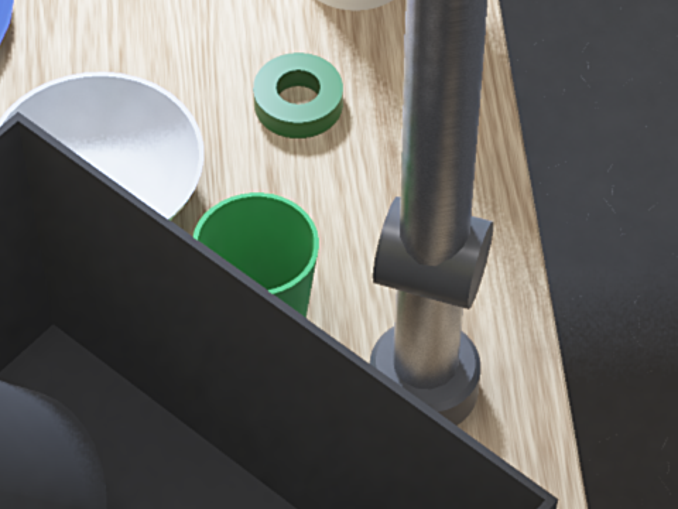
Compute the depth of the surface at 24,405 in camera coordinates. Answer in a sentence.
The camera is separated from the surface at 24,405 by 4.2 feet.
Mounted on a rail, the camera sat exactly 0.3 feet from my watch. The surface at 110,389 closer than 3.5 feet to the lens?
no
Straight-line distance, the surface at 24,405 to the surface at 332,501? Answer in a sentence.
In the real scene, the surface at 24,405 and the surface at 332,501 are separated by 0.7 feet, point to point.
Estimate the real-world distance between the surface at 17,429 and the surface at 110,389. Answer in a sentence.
As the crow flies, the surface at 17,429 to the surface at 110,389 is 0.7 feet.
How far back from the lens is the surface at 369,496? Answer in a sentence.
The distance from the camera to the surface at 369,496 is 4.4 feet.
